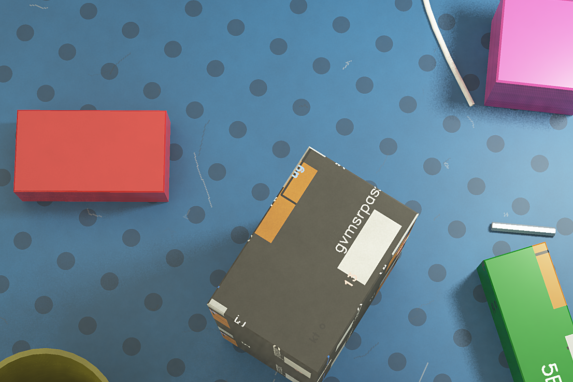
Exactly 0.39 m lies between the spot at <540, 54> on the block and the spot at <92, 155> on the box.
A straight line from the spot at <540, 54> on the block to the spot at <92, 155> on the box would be 0.39 m long.
